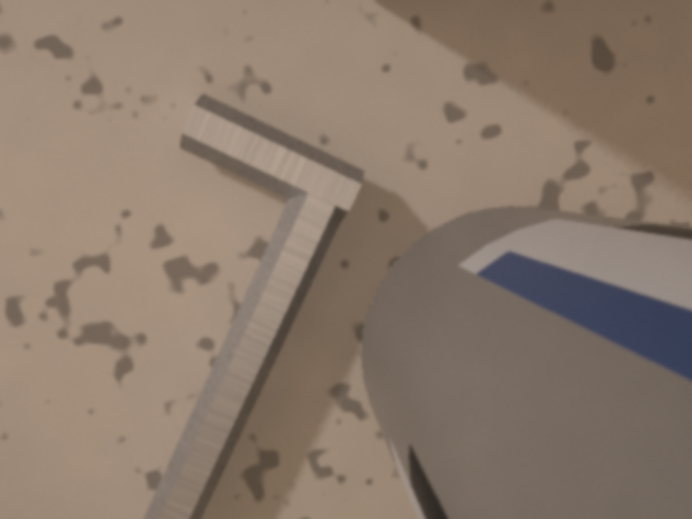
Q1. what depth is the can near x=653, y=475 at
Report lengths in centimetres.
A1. The can near x=653, y=475 sits about 3.9 cm away.

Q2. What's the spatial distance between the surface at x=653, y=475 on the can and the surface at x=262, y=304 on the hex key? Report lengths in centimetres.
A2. That's roughly 8.7 cm.

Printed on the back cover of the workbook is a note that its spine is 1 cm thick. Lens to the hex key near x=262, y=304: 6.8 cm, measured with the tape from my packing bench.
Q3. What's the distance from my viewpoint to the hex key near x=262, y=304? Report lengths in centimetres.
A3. The depth is 6.8 cm.

